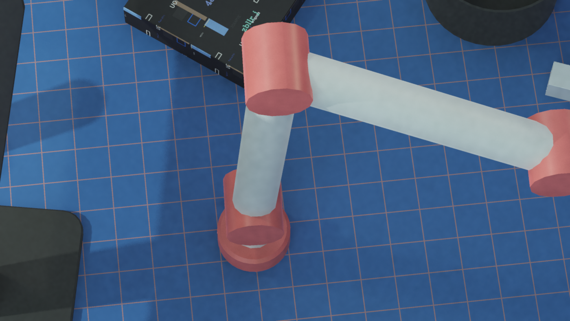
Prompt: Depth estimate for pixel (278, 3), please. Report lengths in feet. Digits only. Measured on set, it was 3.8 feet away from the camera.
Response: 3.8

